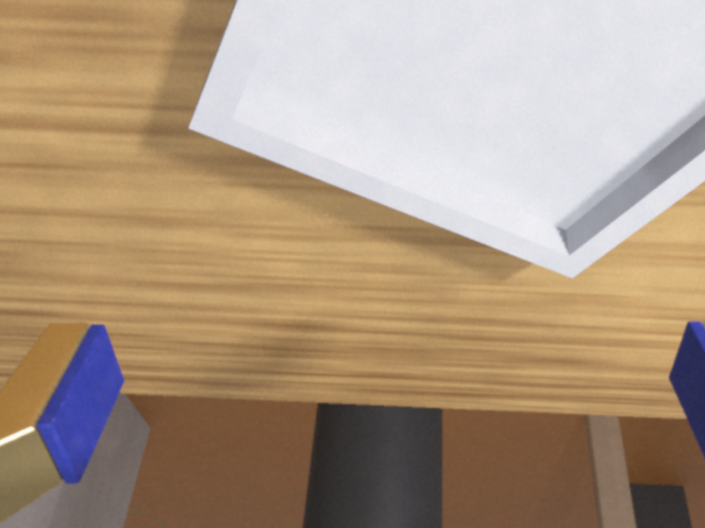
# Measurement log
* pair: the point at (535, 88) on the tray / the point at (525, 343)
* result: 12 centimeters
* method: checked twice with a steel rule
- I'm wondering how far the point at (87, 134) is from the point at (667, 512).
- Roughly 286.9 centimeters.
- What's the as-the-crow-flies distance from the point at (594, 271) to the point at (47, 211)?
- Roughly 16.6 centimeters.
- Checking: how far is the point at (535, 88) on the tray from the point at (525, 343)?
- 12 centimeters.
